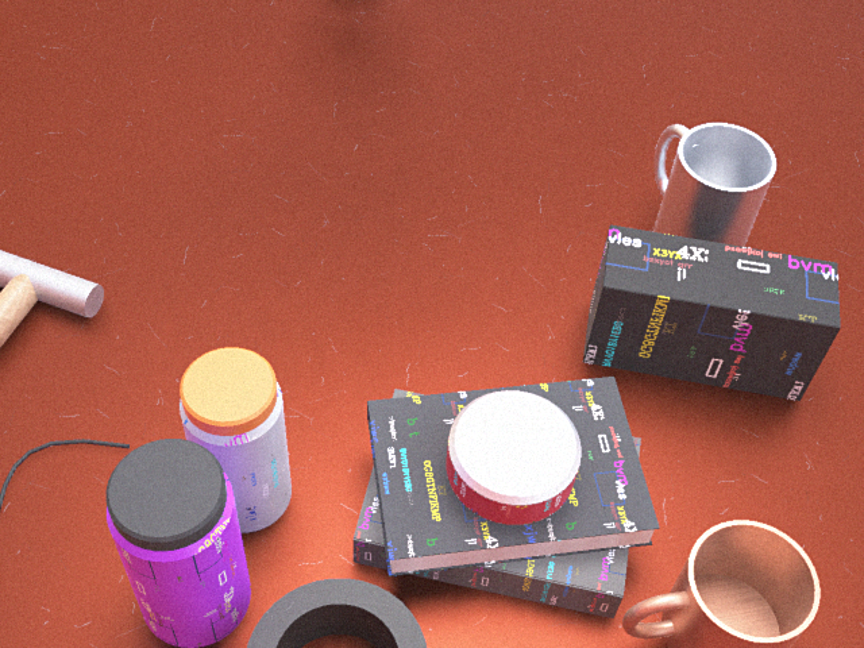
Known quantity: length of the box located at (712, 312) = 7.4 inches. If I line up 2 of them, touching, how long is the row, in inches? 14.8 inches.
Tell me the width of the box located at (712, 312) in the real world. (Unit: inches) 4.7 inches.
